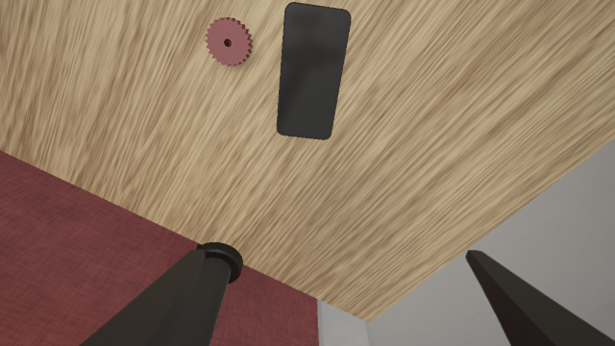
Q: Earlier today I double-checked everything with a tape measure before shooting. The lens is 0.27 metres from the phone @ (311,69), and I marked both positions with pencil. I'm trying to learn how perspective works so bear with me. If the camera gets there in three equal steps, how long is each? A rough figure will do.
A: Going by the figure you gave, it's 0.09 metres.
